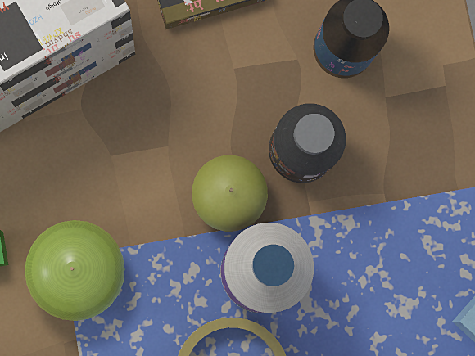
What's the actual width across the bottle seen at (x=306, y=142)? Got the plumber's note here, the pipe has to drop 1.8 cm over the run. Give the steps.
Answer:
Distance from the camera: about 130.0 cm
Opposite edges: (281, 118), (331, 167)
Size in pixels = sqrt((331 - 281)^2 + (167 - 118)^2) = 70 px
Focal length: about 1680 px
Real size = distance from the camera * size in pixels / focal length = 130.0 * 70 / 1680 = 5.4 cm
